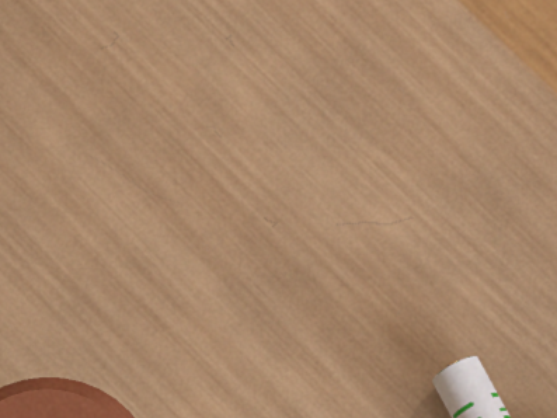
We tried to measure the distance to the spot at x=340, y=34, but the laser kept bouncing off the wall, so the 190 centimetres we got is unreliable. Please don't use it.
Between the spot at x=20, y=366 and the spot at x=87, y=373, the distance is 1.9 centimetres.
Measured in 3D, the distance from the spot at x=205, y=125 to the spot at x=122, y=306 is 5.9 centimetres.
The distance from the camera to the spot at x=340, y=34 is 91.3 centimetres.
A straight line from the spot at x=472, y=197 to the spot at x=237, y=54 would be 8 centimetres long.
